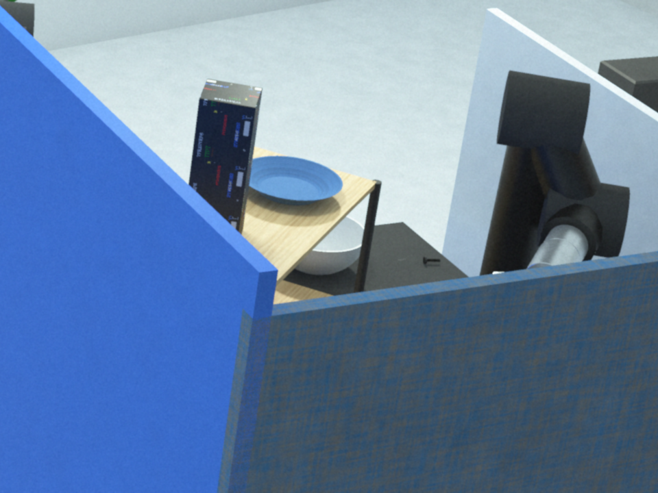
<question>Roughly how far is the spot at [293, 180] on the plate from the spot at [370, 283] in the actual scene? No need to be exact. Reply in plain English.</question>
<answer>Straight-line distance, the spot at [293, 180] on the plate to the spot at [370, 283]: 0.3 meters.</answer>
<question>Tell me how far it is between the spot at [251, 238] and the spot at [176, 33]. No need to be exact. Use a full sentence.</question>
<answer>As the crow flies, the spot at [251, 238] to the spot at [176, 33] is 3.4 meters.</answer>
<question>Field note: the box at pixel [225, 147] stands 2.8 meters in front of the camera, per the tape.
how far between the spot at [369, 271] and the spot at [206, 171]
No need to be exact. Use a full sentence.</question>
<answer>Measured in 3D, the distance from the spot at [369, 271] to the spot at [206, 171] is 0.6 meters.</answer>
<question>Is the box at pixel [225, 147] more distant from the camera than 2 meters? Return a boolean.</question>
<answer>true</answer>
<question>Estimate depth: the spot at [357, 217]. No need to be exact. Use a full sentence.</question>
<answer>The camera is separated from the spot at [357, 217] by 5.3 meters.</answer>
